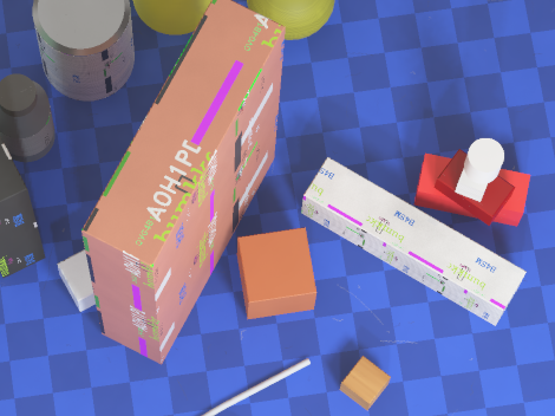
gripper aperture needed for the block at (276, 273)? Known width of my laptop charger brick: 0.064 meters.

Close to 0.05 meters.

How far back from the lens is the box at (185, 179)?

Close to 1.5 meters.

